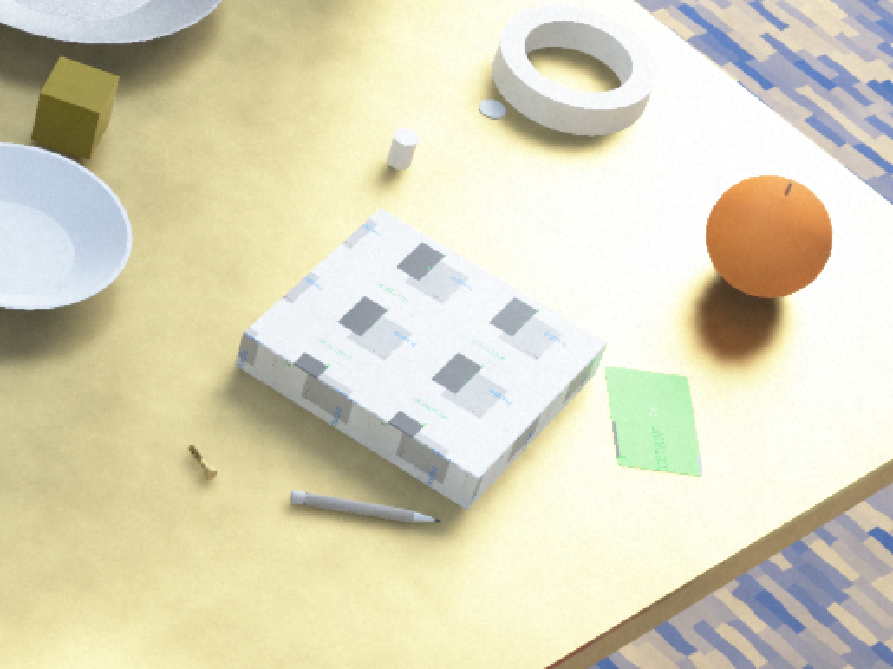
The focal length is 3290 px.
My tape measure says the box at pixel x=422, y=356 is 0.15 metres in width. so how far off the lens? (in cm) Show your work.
Real size = 15.0 cm (as stated)
Edges: (302, 279), (541, 429)
Apparent size = sqrt((541 - 302)^2 + (429 - 279)^2) = 282 px
Distance from the camera = focal length * real size / apparent size = 3290 * 15.0 / 282 = 175.0 cm
